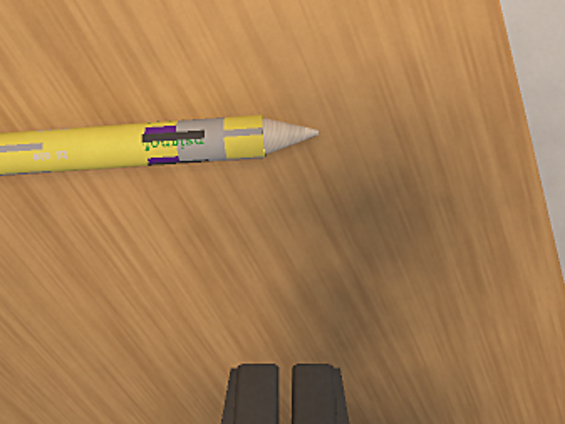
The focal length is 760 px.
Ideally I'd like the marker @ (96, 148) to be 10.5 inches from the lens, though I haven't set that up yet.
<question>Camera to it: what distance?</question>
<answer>8.9 inches</answer>
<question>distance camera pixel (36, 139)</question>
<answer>9 inches</answer>
